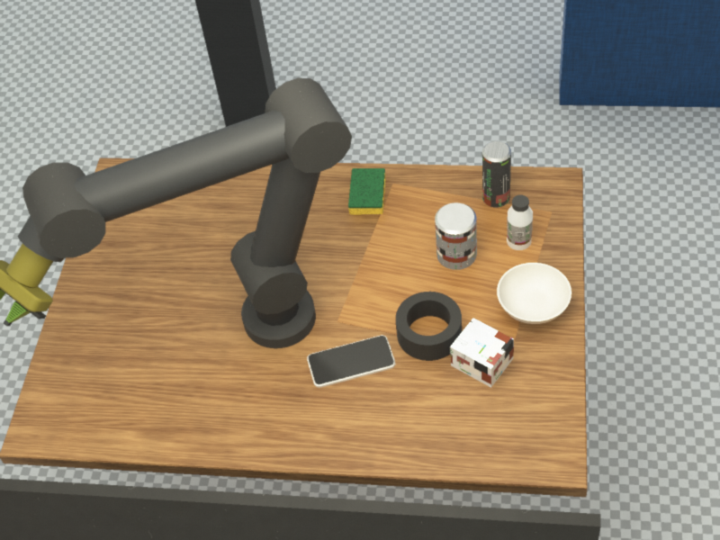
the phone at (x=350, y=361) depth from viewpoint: 2.01 m
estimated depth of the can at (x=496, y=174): 2.13 m
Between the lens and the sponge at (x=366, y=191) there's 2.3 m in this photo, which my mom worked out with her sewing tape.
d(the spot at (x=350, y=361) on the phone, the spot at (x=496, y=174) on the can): 0.46 m
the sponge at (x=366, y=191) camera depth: 2.3 m
